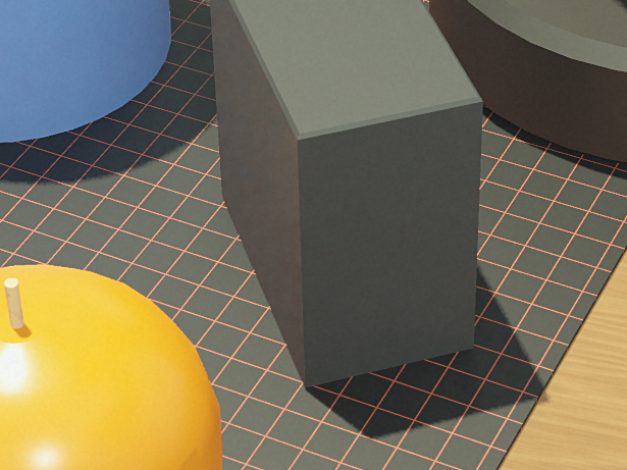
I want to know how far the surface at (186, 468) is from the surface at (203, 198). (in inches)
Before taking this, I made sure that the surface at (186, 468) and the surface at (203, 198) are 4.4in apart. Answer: 4.4in
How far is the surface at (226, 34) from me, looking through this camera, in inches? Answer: 15.6in
